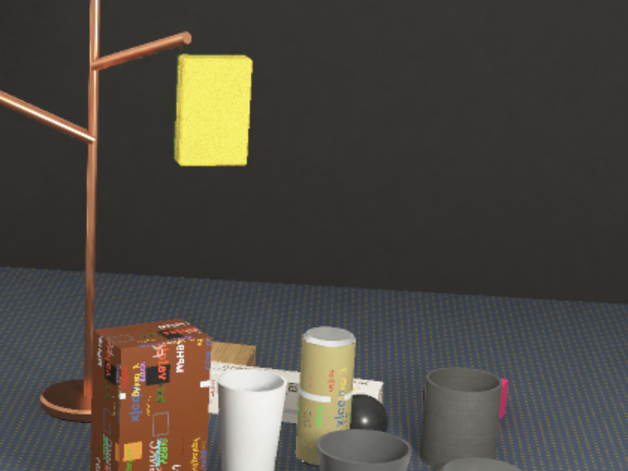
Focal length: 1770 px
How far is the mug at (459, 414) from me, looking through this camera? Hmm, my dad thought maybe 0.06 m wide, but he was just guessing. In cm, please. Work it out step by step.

Actual size ≈ 7.4 cm
Edges: (423, 416), (498, 421)
Size in the image = √((498 - 423)² + (421 - 416)²) = 75 px
Distance from the camera = focal length · actual size / size in the image = 1770 · 7.4 / 75 = 174.6 cm
